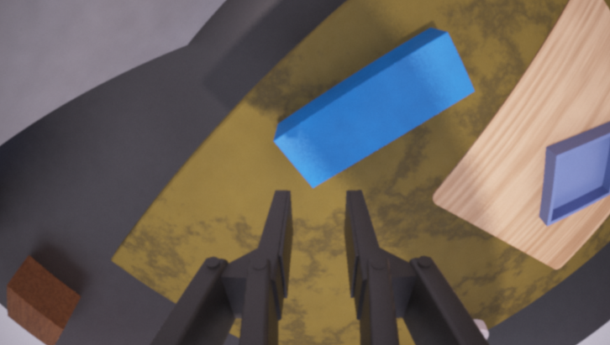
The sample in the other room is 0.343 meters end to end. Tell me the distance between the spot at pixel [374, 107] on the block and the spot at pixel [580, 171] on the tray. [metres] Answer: approx. 0.268 metres
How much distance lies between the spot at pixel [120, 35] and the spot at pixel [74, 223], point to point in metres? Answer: approx. 1.442 metres
